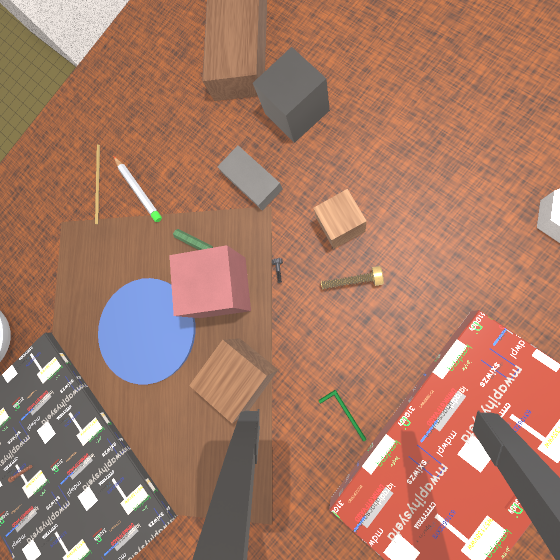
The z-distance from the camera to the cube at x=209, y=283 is 27cm.
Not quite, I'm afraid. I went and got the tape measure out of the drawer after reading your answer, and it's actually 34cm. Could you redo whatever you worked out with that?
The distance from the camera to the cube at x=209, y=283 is 34cm.
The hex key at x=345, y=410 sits 35cm from the camera.
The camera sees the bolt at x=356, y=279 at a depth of 36cm.
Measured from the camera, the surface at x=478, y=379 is 32cm away.
